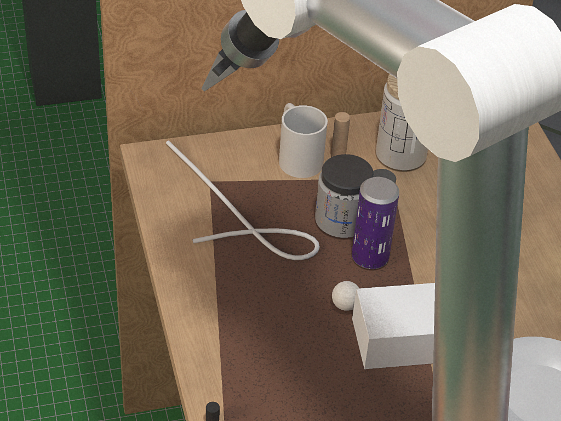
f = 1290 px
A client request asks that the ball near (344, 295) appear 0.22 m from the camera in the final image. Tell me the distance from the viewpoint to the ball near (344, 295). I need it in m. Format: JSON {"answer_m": 1.72}
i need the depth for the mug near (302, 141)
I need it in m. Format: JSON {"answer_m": 1.88}
